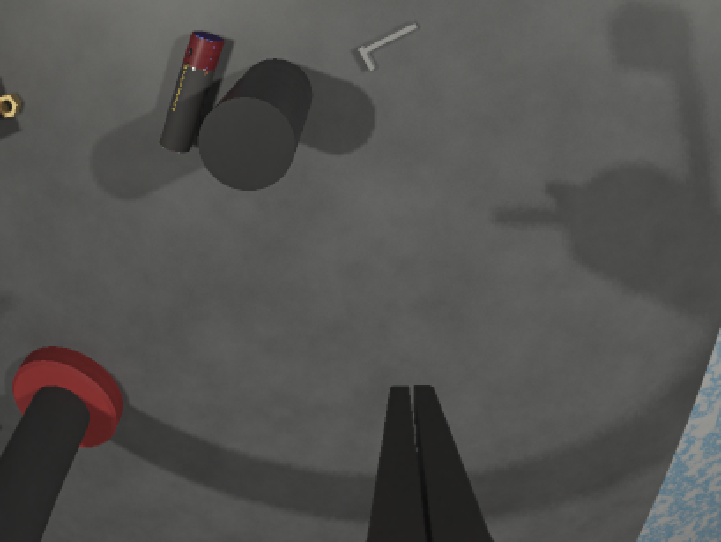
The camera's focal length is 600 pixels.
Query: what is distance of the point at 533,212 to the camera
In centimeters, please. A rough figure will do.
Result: Around 35 centimetres
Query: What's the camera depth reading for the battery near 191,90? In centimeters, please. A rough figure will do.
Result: Around 30 centimetres
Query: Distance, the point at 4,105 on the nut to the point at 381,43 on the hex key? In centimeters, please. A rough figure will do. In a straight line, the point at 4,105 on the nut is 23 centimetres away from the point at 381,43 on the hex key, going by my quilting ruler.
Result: 23 centimetres
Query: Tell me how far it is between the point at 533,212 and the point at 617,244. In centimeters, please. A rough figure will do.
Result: Around 6 centimetres
